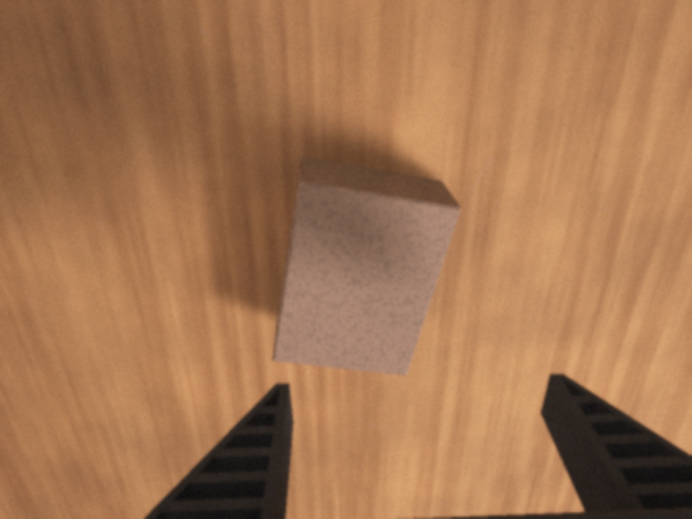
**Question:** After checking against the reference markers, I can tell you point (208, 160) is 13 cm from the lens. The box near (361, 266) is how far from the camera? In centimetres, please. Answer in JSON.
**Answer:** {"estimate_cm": 12}

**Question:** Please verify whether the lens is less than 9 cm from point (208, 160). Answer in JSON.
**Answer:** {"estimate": false}

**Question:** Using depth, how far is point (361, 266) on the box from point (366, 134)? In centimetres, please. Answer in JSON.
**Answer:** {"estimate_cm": 4}

